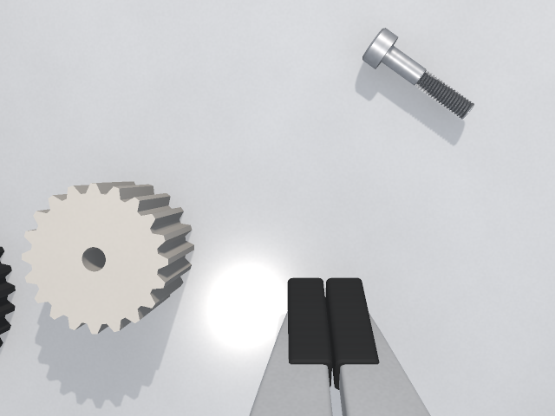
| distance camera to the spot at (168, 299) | 14.5 centimeters |
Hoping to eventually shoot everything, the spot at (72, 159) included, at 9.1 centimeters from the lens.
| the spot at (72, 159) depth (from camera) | 14.5 centimeters |
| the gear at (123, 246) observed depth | 12.1 centimeters |
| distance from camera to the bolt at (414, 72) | 12.8 centimeters |
